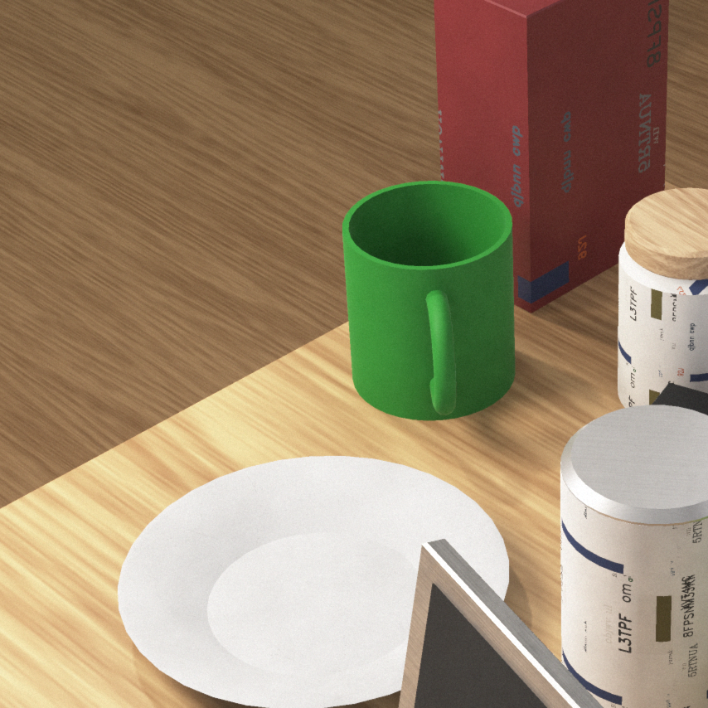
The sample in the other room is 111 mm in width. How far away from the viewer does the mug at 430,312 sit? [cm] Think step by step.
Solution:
Real size: about 7.7 cm
Edges: (348, 303), (513, 298)
Size in pixels = sqrt((513 - 348)^2 + (303 - 298)^2) = 165 px
Focal length: about 2340 px
Depth = focal length * real size / size in pixels = 2340 * 7.7 / 165 = 109.2 cm
